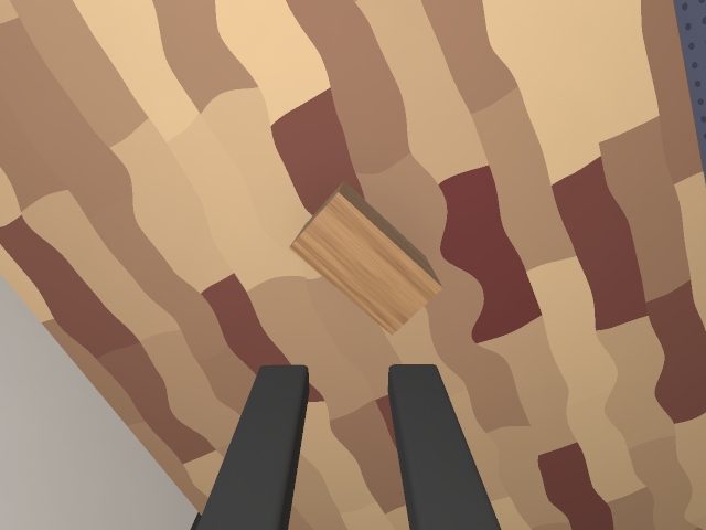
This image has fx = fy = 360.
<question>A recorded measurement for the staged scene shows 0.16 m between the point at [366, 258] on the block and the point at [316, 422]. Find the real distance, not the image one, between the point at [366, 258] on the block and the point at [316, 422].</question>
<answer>0.16 m</answer>
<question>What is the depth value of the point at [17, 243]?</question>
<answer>0.233 m</answer>
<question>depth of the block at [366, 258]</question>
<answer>0.175 m</answer>
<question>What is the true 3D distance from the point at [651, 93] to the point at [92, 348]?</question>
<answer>0.384 m</answer>
